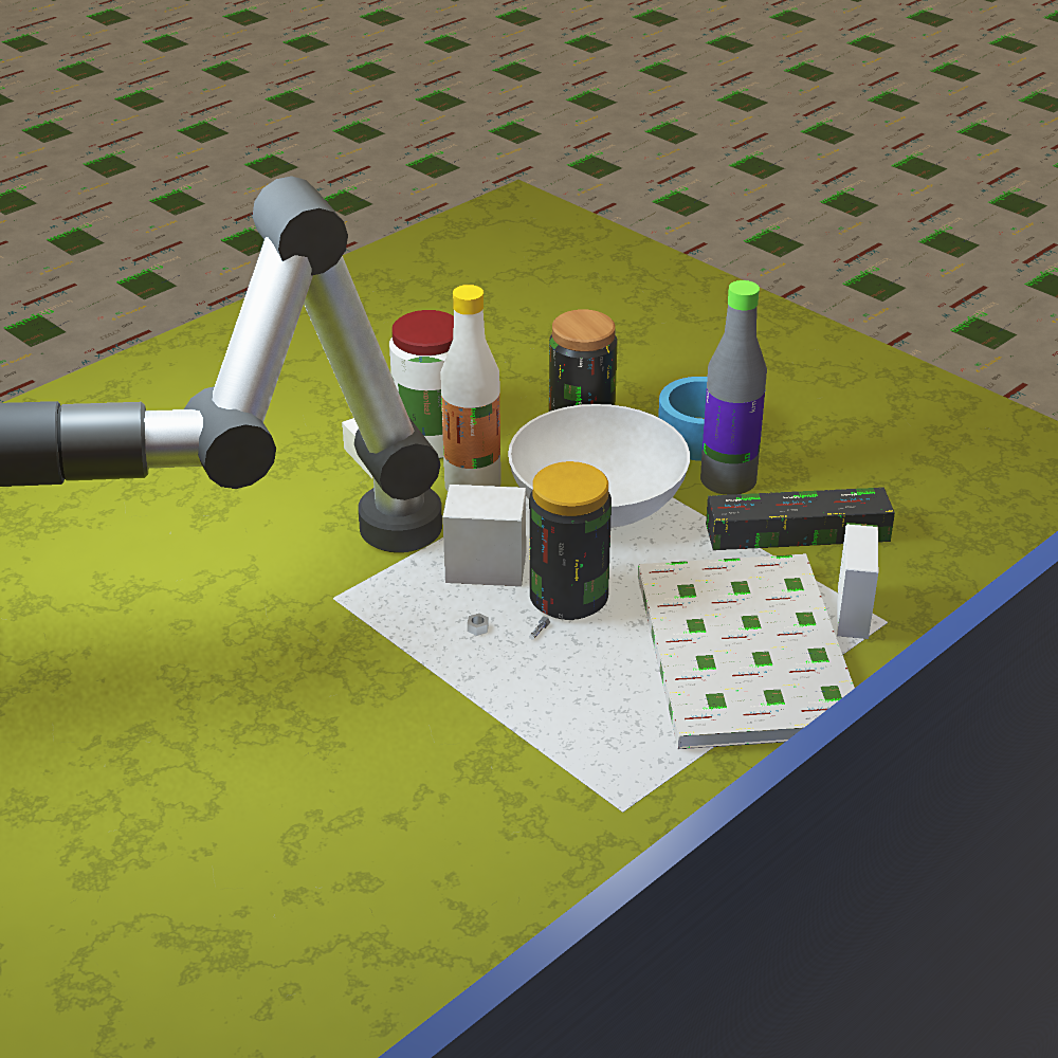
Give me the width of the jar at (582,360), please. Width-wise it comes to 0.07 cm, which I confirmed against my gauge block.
It looks closer to 0.07 metres, so I'd double-check that 0.07 cm.
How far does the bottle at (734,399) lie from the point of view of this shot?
1.79 metres
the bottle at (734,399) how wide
0.06 metres
